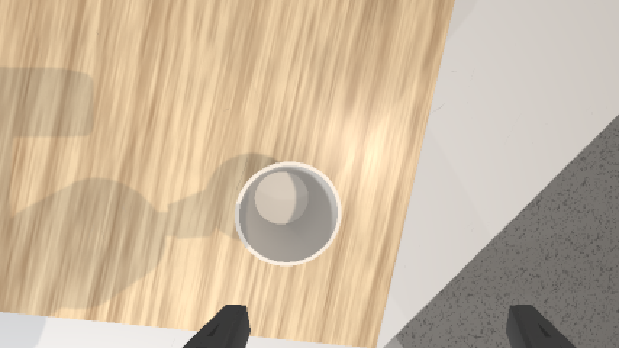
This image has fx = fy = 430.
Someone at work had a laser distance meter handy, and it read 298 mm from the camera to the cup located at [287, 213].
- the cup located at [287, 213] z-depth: 298 mm
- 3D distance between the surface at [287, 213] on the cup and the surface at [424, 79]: 137 mm
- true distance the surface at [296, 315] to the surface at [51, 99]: 205 mm
